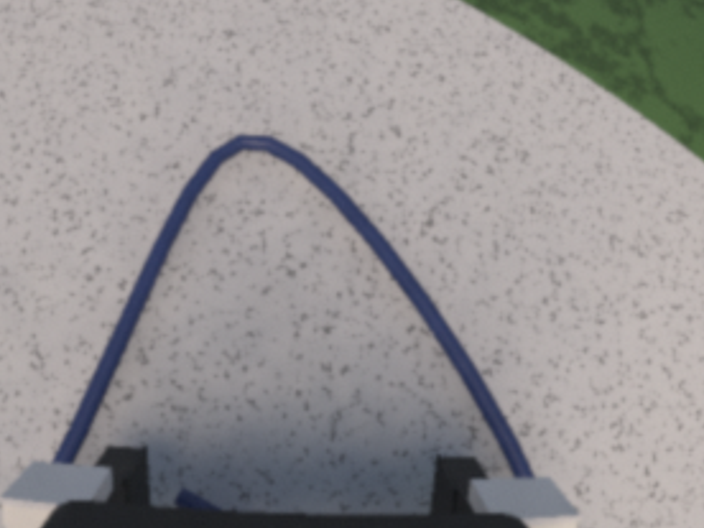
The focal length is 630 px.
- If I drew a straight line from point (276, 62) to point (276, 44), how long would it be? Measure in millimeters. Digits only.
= 9
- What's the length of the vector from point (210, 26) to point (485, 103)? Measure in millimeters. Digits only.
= 110
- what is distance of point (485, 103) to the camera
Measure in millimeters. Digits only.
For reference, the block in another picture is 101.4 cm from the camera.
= 231
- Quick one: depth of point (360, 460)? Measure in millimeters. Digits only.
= 172
